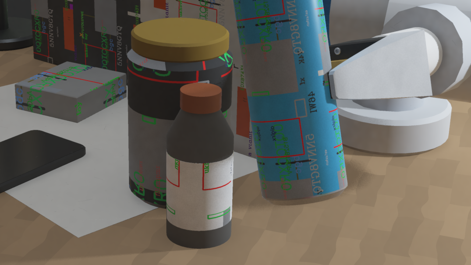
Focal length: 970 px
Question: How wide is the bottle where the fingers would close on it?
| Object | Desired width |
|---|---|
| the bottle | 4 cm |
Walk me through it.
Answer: Distance ≈ 71.2 cm
Edge pixels: (166, 165), (233, 165)
Span in the image = 233 − 166 = 67 px
Physical span = distance × span in the image / focal length = 71.2 × 67 / 970 = 4.9 cm
